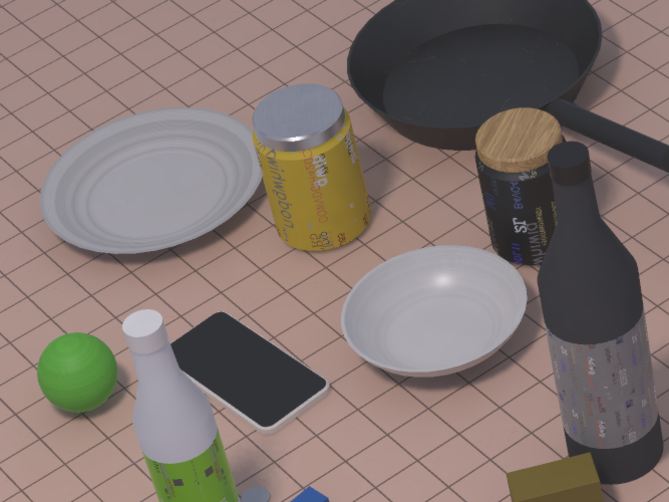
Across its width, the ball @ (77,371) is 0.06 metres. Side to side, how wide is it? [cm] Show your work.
Actual span ≈ 6.0 cm (given)
So the width is 6.0 cm.
